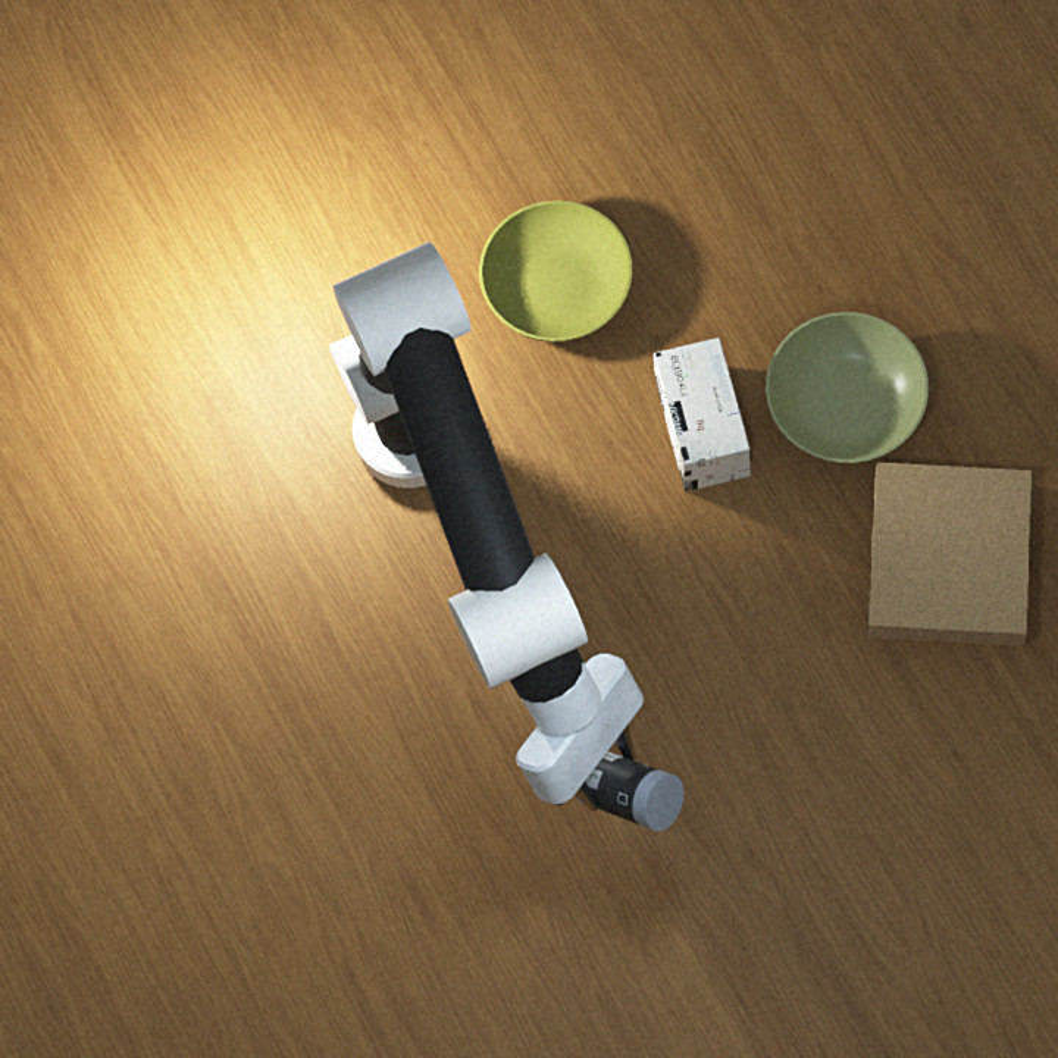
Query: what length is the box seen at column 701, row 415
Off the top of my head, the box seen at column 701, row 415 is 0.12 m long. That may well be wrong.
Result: Roughly 0.14 m
